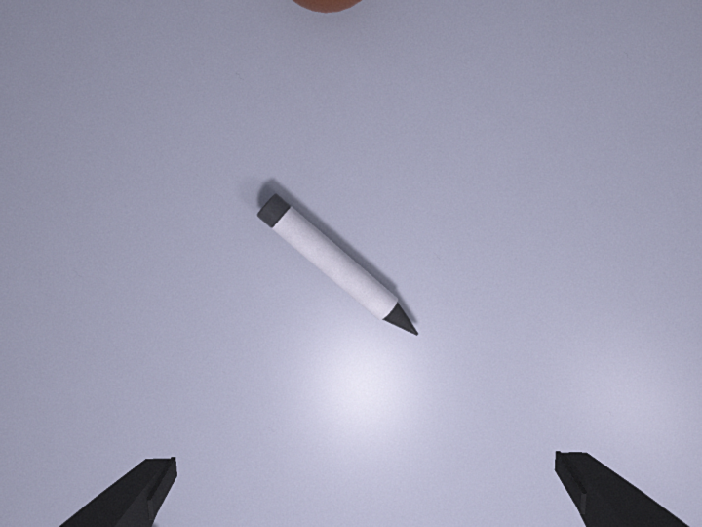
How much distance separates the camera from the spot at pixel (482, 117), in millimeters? About 356 mm
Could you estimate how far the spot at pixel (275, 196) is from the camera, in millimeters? About 353 mm
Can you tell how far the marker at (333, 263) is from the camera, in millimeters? About 357 mm
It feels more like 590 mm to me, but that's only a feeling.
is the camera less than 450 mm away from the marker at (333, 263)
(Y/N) Y
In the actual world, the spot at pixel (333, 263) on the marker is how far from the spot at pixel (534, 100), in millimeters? About 155 mm
